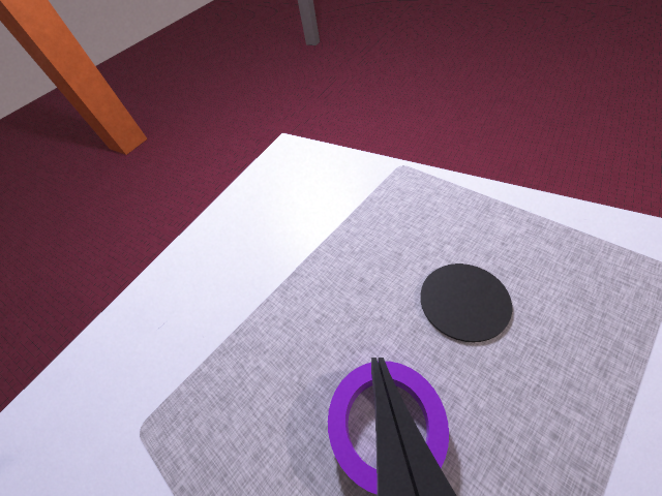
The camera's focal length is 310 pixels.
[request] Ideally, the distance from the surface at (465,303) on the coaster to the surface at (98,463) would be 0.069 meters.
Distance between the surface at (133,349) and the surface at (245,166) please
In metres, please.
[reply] The straight-line distance between the surface at (133,349) and the surface at (245,166) is 1.758 meters.
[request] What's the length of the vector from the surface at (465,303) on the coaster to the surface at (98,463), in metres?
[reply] As the crow flies, the surface at (465,303) on the coaster to the surface at (98,463) is 0.433 meters.
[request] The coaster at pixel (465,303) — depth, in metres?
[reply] The coaster at pixel (465,303) is at a depth of 0.362 meters.
